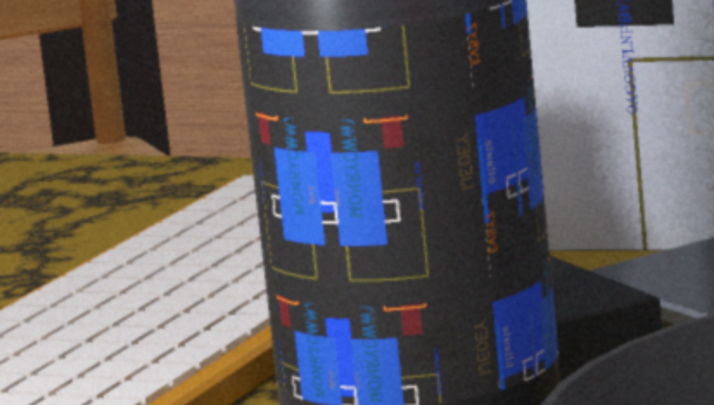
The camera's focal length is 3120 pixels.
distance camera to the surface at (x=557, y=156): 48 inches
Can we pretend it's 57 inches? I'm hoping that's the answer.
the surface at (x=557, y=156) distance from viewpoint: 48 inches
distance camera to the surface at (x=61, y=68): 153.6 inches
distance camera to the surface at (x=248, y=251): 47.7 inches
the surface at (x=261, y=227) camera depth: 37.4 inches
